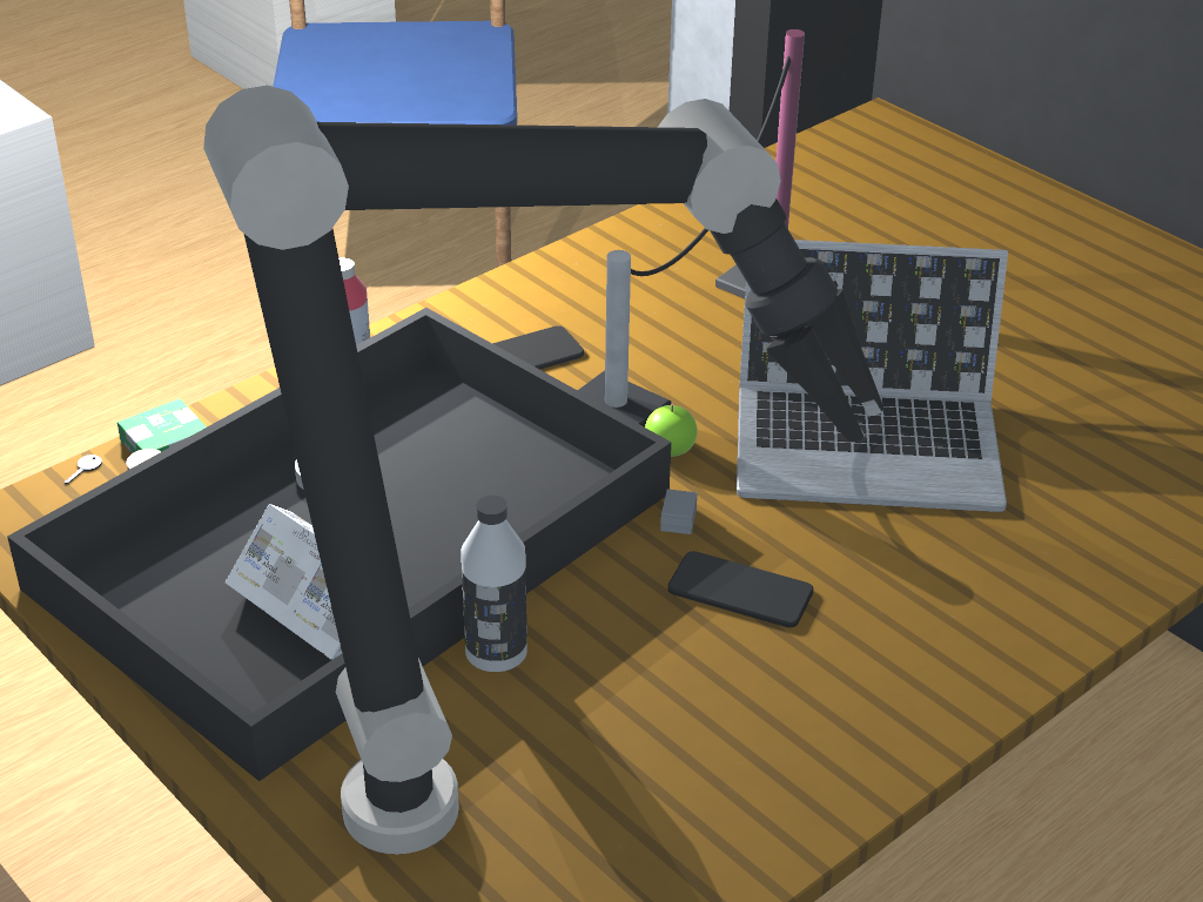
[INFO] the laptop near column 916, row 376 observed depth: 2.26 m
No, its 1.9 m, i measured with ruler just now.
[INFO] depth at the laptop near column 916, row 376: 1.9 m
